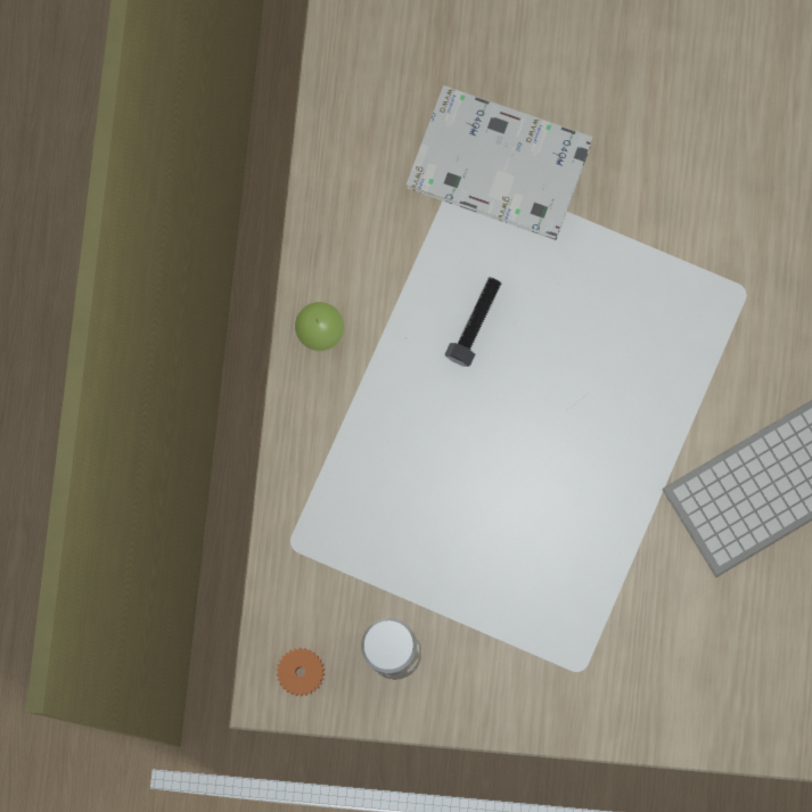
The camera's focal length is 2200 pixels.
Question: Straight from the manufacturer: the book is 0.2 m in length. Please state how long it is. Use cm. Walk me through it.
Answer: Actual size = 20.0 cm (given)
So the length is 20.0 cm.
